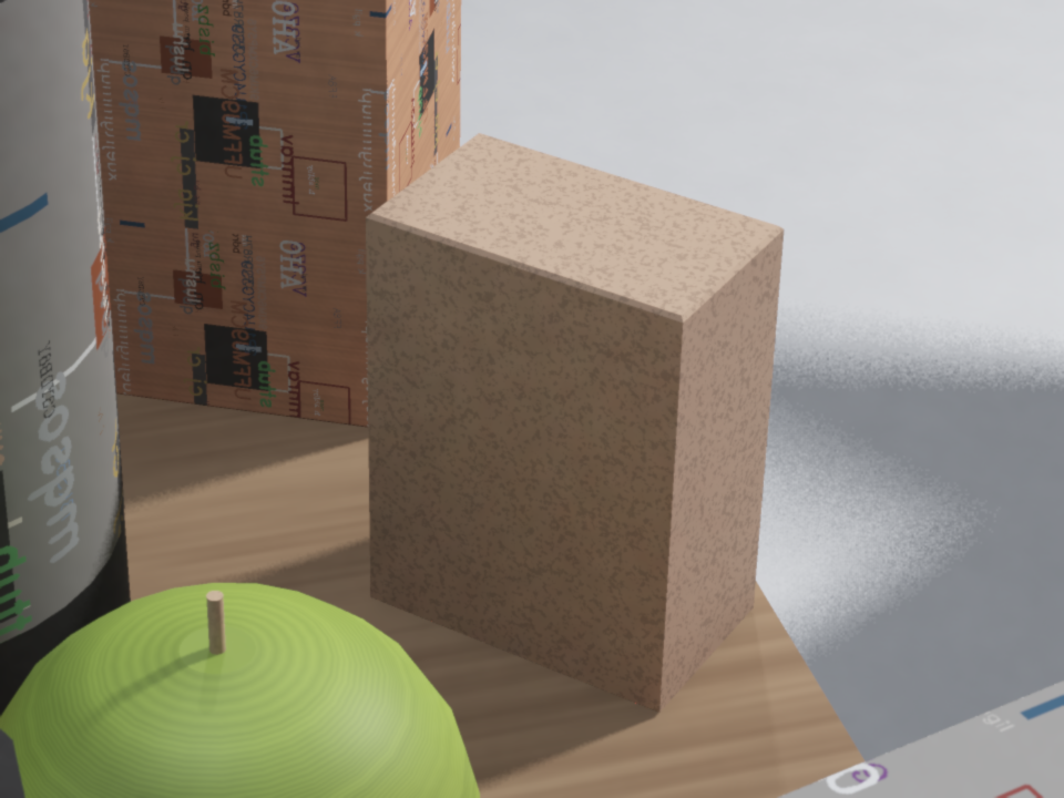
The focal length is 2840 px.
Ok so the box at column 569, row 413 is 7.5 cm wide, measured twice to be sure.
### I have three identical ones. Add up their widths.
That would be 22.5 cm.

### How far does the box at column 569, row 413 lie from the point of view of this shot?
Depth: 50.9 cm.

